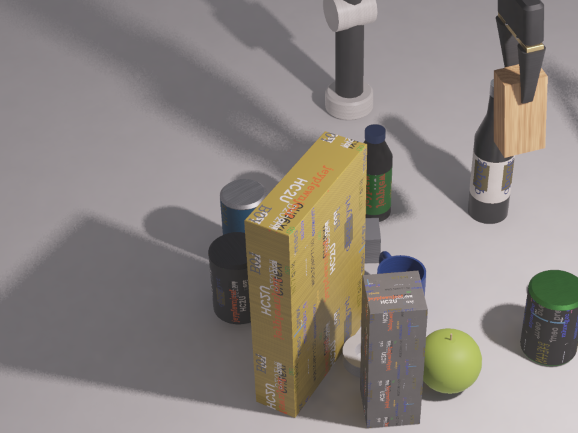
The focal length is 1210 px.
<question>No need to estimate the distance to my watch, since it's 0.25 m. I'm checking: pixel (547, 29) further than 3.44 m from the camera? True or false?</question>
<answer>false</answer>
